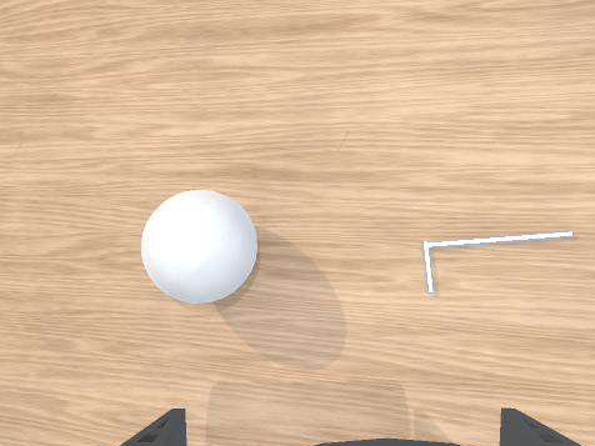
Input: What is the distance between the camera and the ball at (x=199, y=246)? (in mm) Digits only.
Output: 198
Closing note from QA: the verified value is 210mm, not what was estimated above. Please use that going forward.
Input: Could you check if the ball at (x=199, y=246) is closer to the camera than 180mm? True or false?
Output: False.
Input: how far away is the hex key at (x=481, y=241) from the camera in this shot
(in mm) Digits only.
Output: 234
